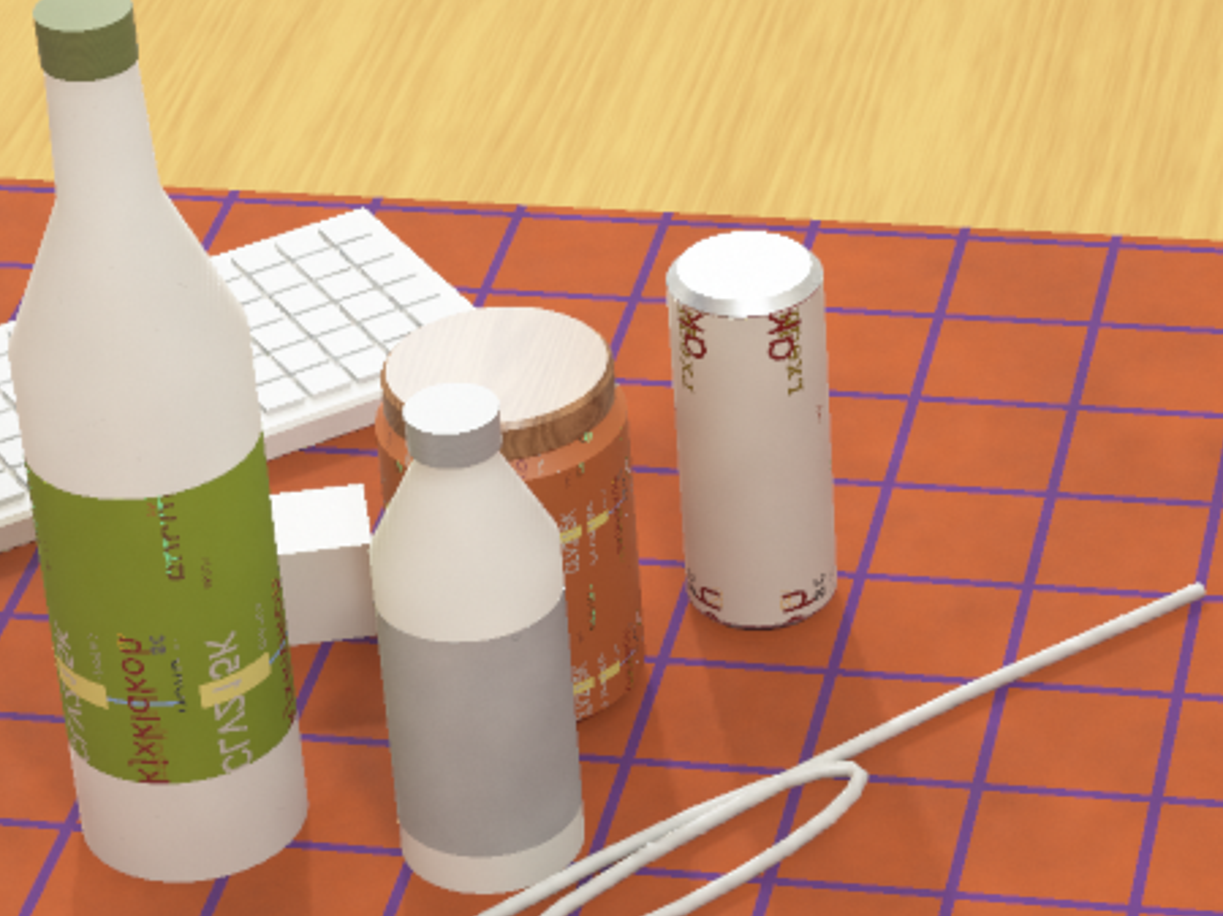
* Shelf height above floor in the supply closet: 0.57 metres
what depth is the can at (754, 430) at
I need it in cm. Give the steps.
Physical size ~ 14.0 cm
Endpoints: (741, 232), (767, 628)
Size in the image = sqrt((767 - 741)**2 + (628 - 232)**2) = 397 px
Focal length ~ 4990 px
Depth = focal length * physical size / size in the image = 4990 * 14.0 / 397 = 176.0 cm
